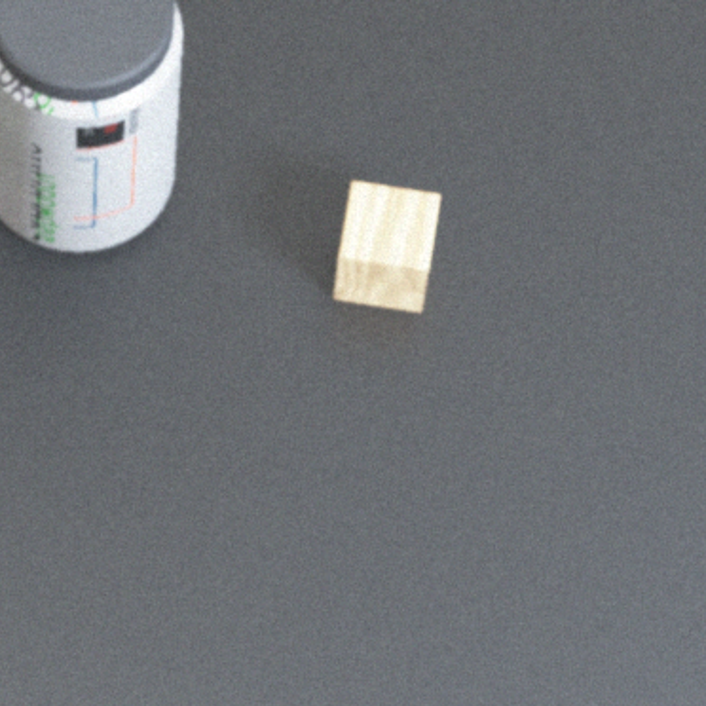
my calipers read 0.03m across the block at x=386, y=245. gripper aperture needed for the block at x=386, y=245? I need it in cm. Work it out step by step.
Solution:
Physical span = 3.0 cm (given)
So the width is 3.0 cm.
